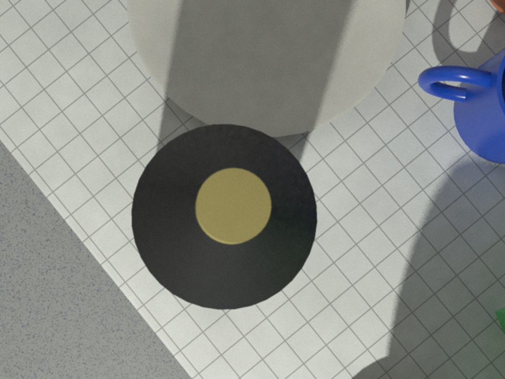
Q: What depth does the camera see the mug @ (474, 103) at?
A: approx. 70 centimetres
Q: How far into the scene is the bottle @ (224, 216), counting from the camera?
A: approx. 44 centimetres
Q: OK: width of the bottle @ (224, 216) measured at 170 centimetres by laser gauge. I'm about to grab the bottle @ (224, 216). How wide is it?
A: 170 centimetres can't be right. It looks like about 9 centimetres.
